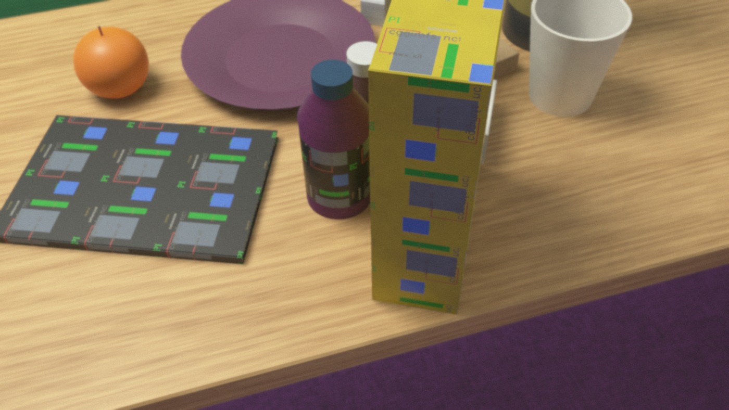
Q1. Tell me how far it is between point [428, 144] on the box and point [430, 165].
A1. About 1.6 centimeters.

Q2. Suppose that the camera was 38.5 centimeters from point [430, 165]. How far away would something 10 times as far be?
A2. 385 centimeters.

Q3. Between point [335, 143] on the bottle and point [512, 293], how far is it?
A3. About 16 centimeters.

